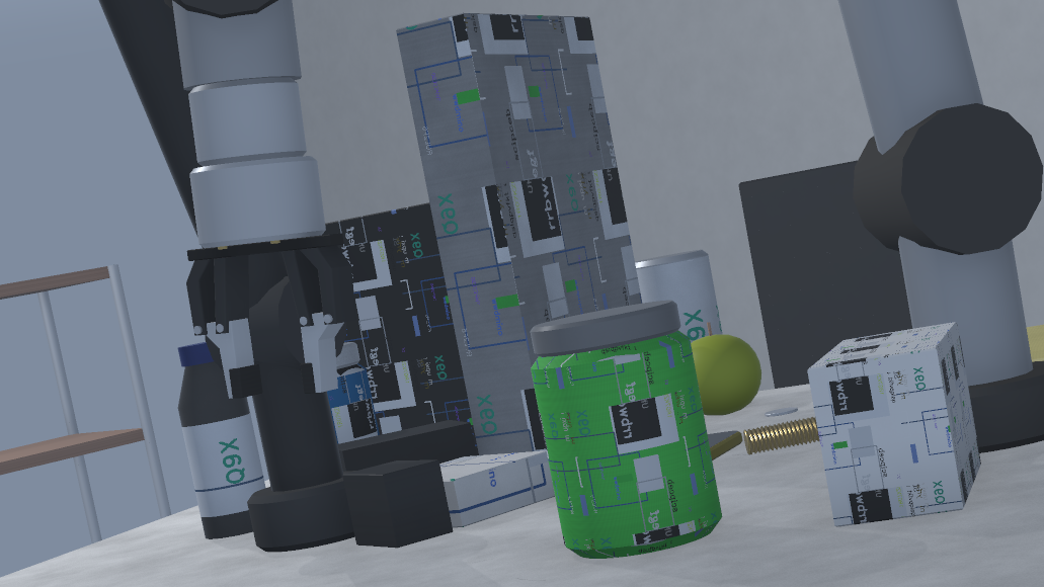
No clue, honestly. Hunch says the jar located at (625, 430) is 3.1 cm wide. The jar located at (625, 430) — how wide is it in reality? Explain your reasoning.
Depth ≈ 96.4 cm
Edges: (545, 445), (704, 417)
Size in pixels = √((704 − 545)² + (445 − 417)²) = 161 px
Focal length ≈ 1980 px
Physical size = depth × size in pixels / focal length = 96.4 × 161 / 1980 = 7.8 cm
